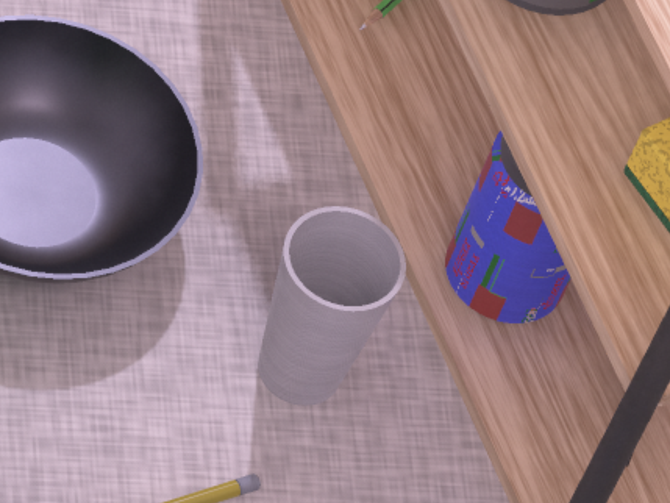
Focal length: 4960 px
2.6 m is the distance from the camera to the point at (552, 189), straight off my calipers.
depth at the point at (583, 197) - 2.6 m
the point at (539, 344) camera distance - 2.8 m
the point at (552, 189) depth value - 2.6 m
